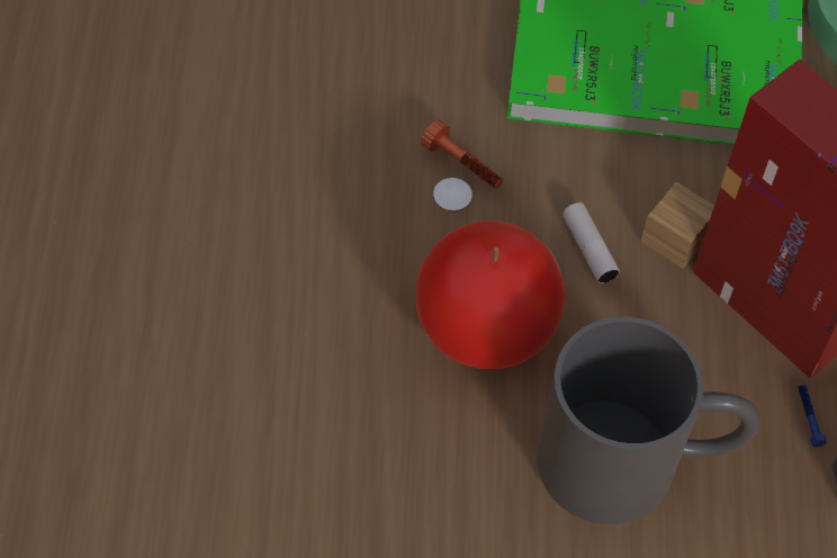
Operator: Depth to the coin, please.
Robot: 42.6in
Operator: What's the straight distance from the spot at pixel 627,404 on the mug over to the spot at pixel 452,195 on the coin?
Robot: 6.7in
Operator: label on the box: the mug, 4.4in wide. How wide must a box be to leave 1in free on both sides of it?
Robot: 6.4in
